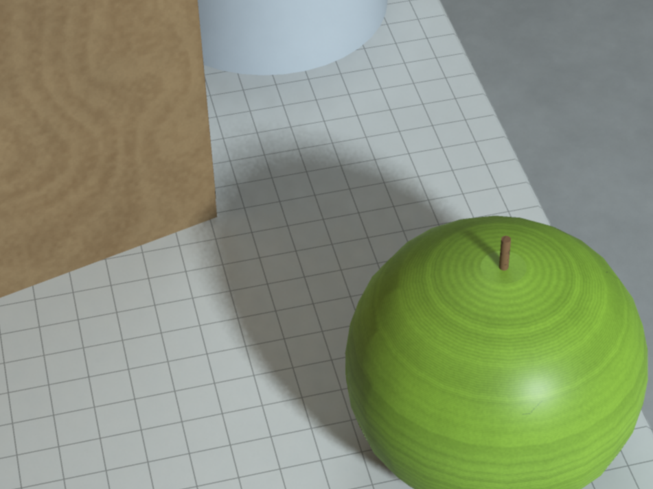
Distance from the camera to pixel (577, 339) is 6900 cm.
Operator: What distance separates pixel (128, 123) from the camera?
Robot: approximately 49.5 cm
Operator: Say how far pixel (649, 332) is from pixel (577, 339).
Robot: approximately 105.8 cm
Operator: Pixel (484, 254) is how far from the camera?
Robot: approximately 41.9 cm
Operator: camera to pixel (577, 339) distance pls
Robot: That 6900 cm doesn't fit this picture. I'd estimate 40.7 cm.
